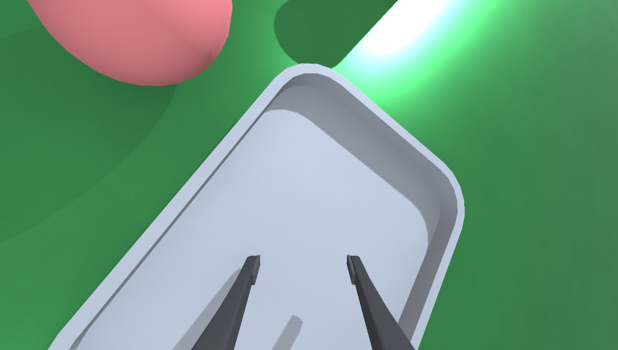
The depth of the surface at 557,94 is 257 mm.
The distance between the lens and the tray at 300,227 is 144 mm.
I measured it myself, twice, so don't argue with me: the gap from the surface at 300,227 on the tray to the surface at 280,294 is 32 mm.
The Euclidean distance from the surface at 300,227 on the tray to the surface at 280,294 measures 32 mm.
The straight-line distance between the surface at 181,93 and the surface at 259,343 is 119 mm.
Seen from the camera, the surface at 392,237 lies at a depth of 160 mm.
